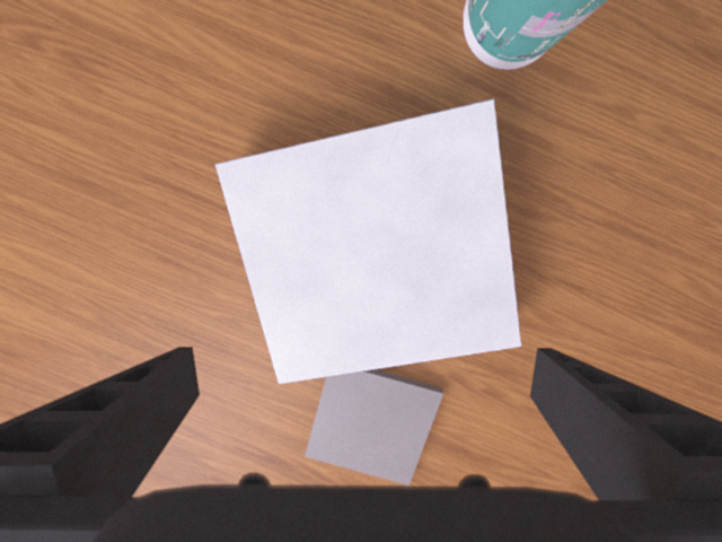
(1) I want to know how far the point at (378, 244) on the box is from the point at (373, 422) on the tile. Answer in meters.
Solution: 0.175 m
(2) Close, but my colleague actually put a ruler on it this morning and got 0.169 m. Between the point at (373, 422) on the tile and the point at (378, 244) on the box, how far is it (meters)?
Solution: 0.169 m
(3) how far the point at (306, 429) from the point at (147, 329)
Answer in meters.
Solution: 0.173 m
